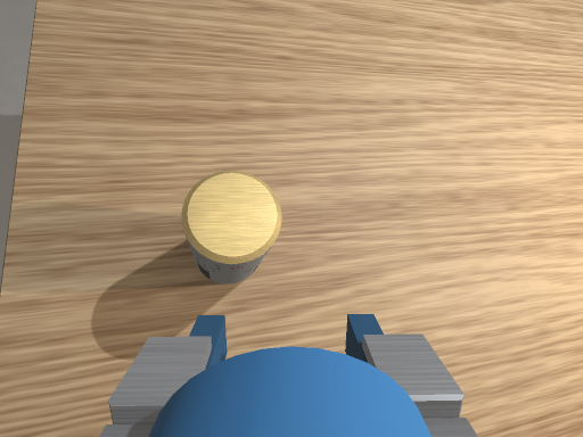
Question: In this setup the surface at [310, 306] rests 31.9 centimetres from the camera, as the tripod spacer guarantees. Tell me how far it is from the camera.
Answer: 31.9 centimetres

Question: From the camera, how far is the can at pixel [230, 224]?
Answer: Approximately 20.2 centimetres

